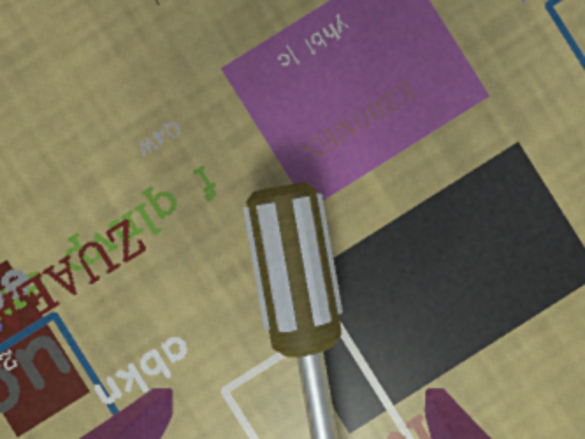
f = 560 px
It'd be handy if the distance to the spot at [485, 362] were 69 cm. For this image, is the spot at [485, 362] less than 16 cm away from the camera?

no

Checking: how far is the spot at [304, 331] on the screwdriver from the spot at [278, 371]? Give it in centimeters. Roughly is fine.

~4 cm

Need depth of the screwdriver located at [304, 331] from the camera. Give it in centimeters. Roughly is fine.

~19 cm

